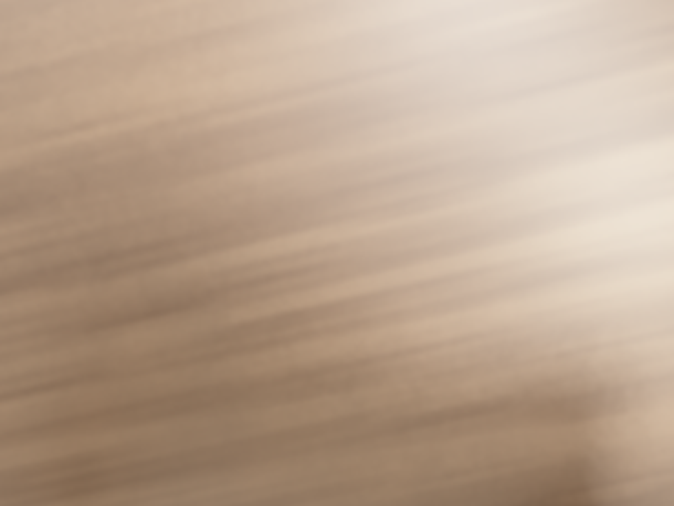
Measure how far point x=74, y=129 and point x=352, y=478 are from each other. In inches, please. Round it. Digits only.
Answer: 2
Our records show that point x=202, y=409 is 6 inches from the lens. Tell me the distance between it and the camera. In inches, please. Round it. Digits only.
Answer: 6
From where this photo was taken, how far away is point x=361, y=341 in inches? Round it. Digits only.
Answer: 6
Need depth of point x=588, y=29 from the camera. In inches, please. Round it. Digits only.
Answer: 5
